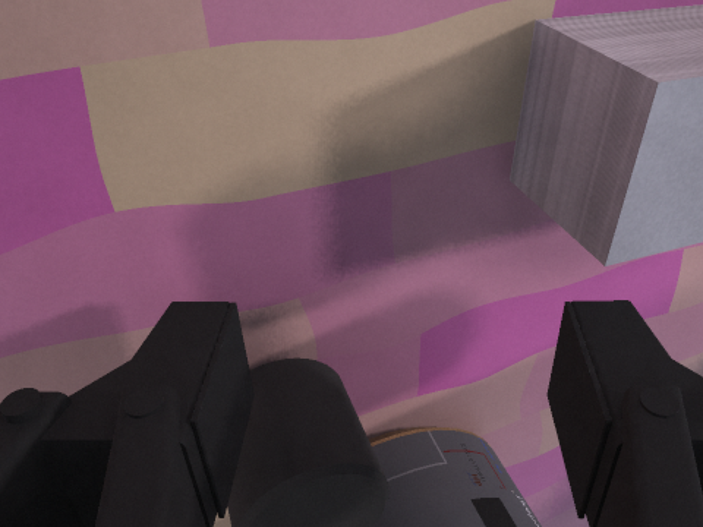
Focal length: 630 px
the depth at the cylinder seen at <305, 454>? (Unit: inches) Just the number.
4.3
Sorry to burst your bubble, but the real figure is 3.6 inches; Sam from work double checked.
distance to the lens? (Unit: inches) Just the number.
3.6
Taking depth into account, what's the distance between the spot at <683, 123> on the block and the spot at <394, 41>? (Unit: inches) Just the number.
1.5
